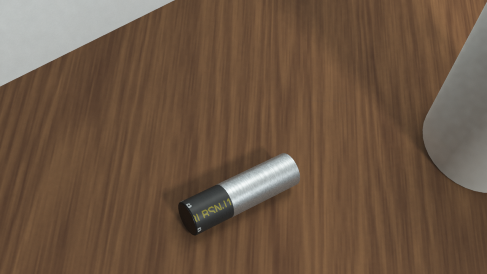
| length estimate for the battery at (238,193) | 51 millimeters |
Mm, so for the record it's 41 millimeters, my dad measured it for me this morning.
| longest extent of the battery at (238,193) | 41 millimeters |
